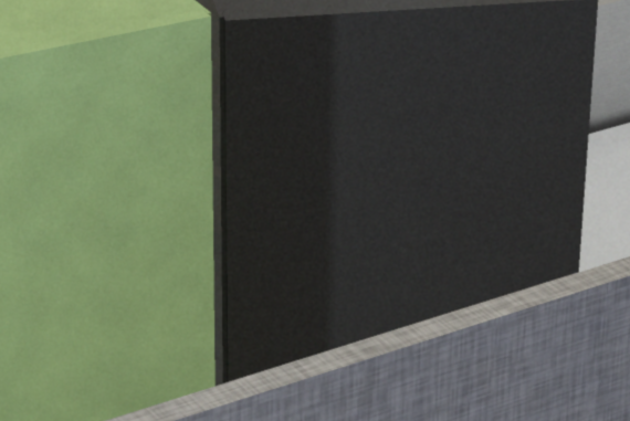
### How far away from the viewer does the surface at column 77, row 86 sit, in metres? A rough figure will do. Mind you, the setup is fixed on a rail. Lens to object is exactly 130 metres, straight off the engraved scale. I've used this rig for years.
Roughly 1.7 metres. The 130 metres figure must have the wrong number or unit.

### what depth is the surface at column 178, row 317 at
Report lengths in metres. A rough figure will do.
about 1.9 metres

